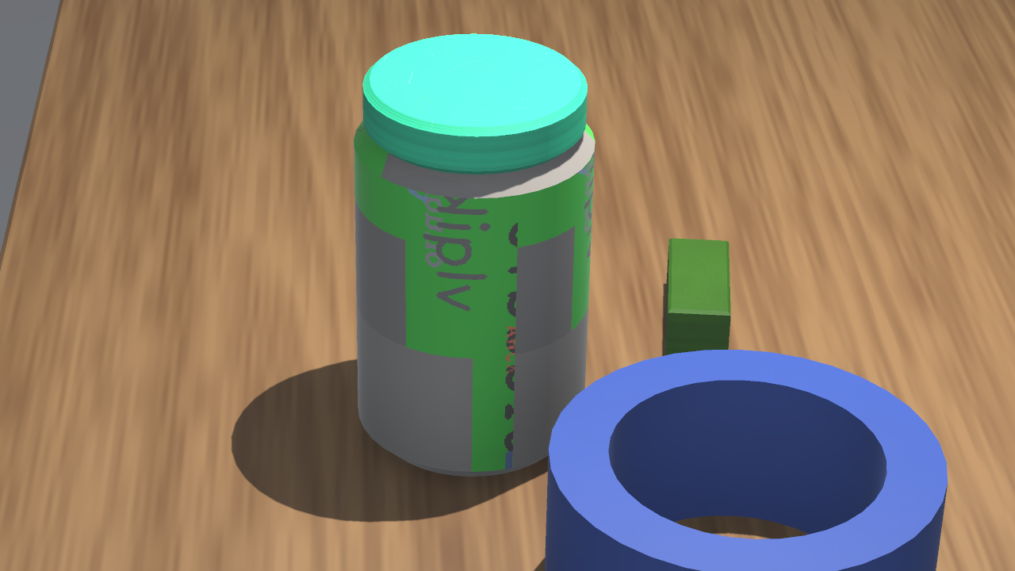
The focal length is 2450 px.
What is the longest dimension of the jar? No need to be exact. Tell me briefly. 5 inches.
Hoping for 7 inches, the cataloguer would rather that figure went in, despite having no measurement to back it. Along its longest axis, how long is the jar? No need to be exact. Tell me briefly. Around 5 inches, longest side.
